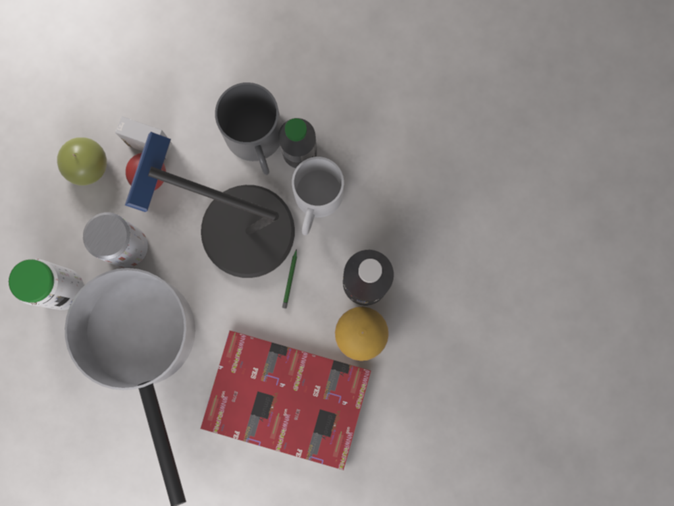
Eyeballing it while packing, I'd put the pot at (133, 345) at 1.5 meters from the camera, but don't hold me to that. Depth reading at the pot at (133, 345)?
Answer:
1.3 meters
